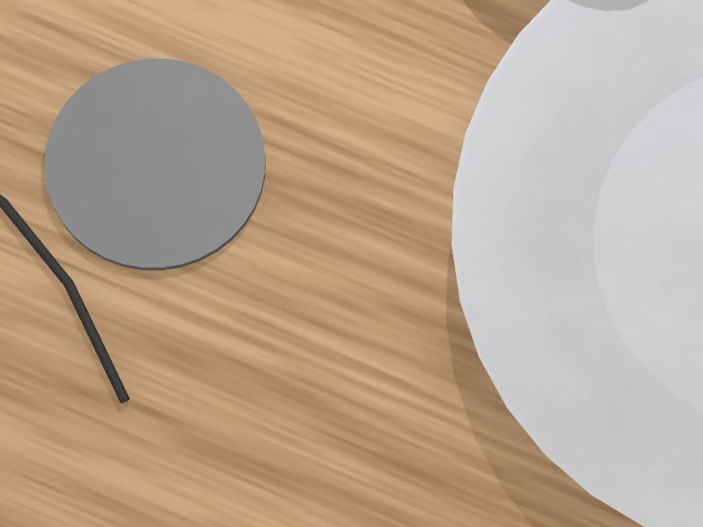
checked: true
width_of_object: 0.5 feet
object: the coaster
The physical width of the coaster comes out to 0.5 feet.
